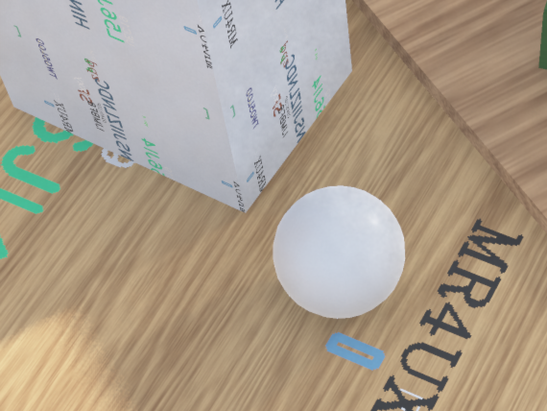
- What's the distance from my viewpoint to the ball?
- 0.377 meters.
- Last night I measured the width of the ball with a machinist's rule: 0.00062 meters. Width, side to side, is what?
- About 0.039 meters, going by the photo. Is 0.00062 meters a typo?
